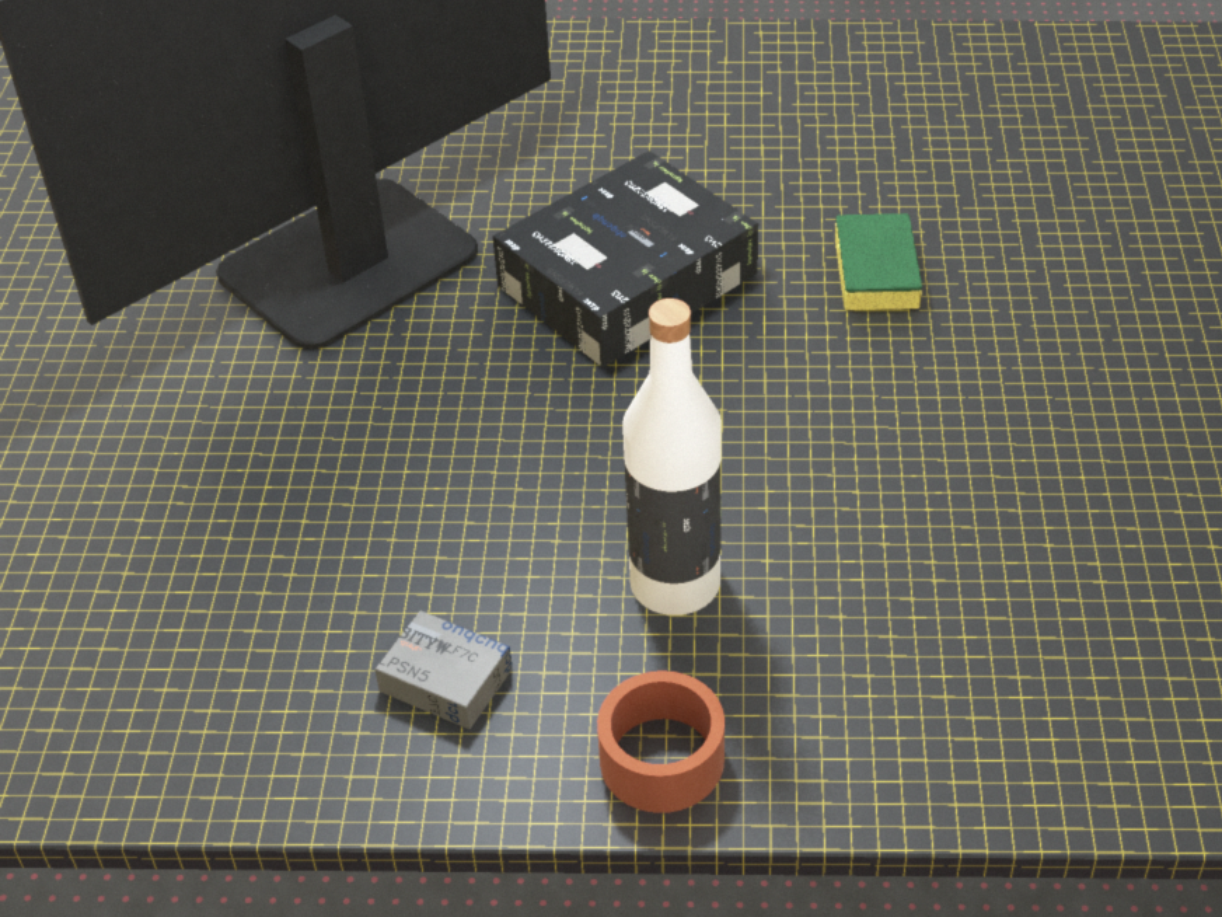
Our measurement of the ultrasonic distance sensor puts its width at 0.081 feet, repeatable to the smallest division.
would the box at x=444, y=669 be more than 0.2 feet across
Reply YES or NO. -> YES
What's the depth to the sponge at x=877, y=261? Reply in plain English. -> Roughly 6 feet.
